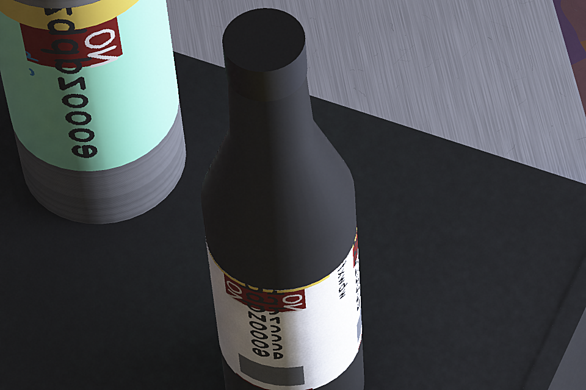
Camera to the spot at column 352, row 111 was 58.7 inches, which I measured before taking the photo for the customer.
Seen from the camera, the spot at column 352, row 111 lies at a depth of 58.7 inches.
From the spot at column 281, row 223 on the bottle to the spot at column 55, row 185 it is 10.1 inches.
